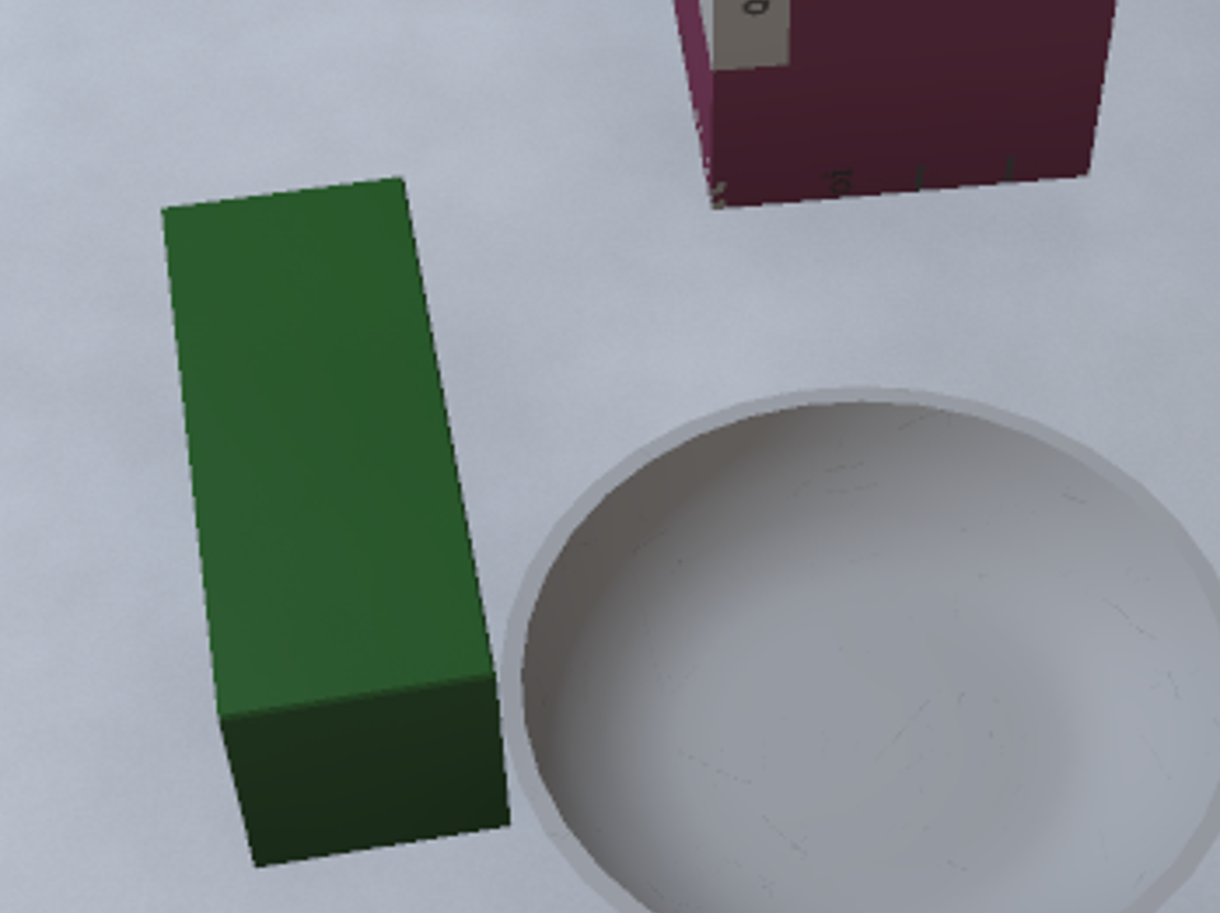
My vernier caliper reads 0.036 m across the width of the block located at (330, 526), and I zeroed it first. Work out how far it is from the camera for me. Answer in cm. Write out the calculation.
Real size ≈ 3.6 cm (as stated)
Edge pixels: (201, 538), (464, 503)
Size in the image = sqrt((464 - 201)^2 + (538 - 503)^2) = 265 px
Focal length ≈ 2750 px
Depth = focal length * real size / size in the image = 2750 * 3.6 / 265 = 37.4 cm
